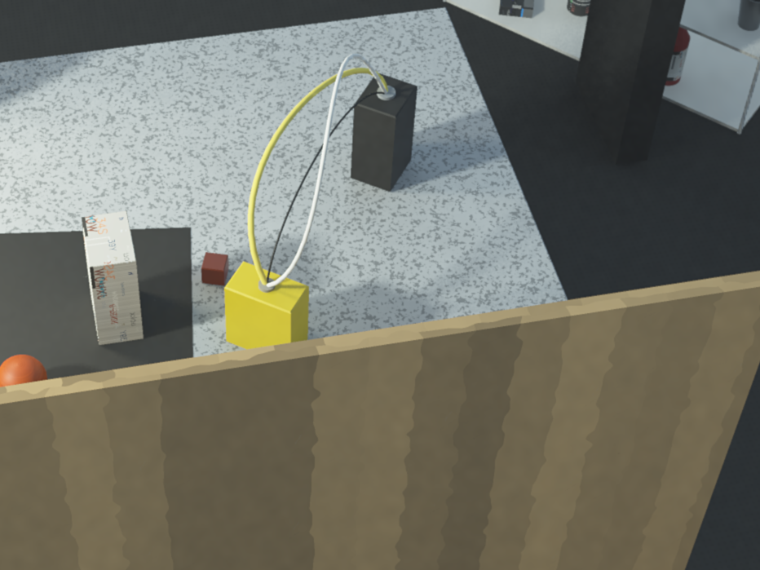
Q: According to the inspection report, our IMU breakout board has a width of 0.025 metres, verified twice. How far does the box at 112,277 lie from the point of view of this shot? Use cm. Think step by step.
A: Real size: about 6.1 cm
Edges: (90, 280), (136, 275)
Apparent size = sqrt((136 - 90)^2 + (280 - 275)^2) = 46 px
Focal length: about 1620 px
Distance = focal length * real size / apparent size = 1620 * 6.1 / 46 = 214.8 cm
